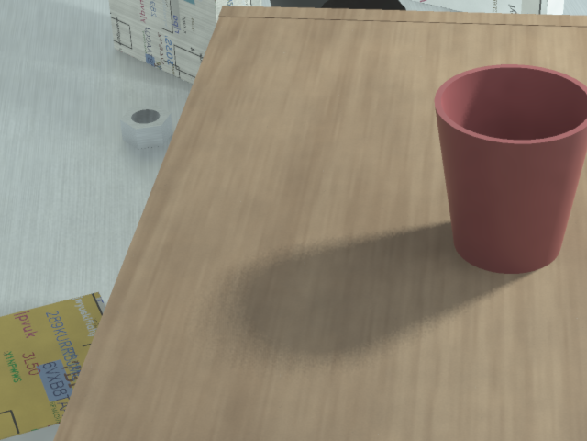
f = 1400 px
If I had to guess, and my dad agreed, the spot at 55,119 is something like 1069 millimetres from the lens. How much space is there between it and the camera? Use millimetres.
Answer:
1267
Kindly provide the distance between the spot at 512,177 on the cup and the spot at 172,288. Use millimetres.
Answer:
163
